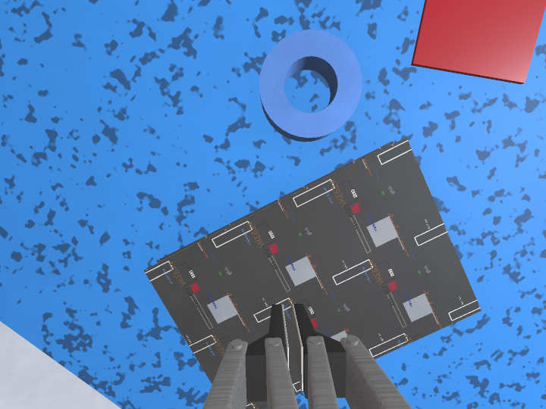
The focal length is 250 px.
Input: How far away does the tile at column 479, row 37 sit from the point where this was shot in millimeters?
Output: 157 millimetres
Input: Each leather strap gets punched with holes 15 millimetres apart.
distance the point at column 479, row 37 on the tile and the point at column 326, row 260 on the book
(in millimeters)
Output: 173 millimetres
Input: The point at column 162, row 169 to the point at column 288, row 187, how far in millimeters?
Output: 88 millimetres
